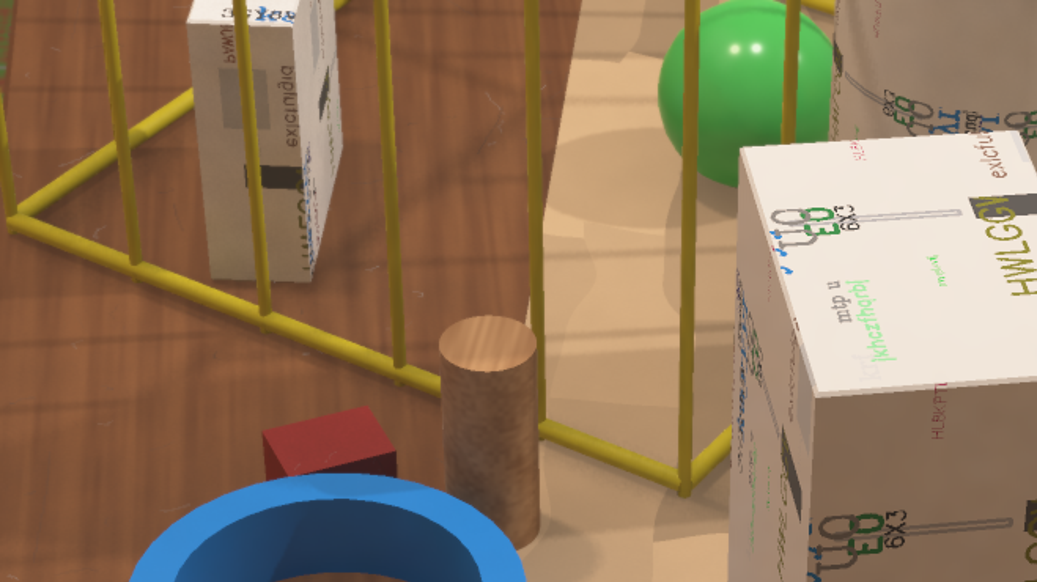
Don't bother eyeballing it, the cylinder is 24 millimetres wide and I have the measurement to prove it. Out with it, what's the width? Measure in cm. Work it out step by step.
Physical size ≈ 2.4 cm, as given
There's nothing to calculate: the width is 2.4 cm.
